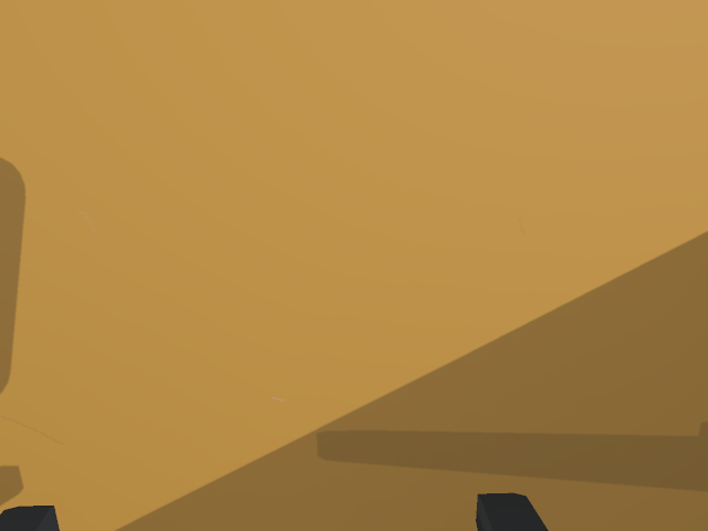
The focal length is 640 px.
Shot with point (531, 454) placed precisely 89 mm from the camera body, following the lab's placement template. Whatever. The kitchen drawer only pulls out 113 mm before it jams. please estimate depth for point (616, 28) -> 70 mm.
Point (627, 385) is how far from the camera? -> 86 mm.
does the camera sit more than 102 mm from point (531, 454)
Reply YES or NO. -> NO.
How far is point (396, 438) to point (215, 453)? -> 25 mm.
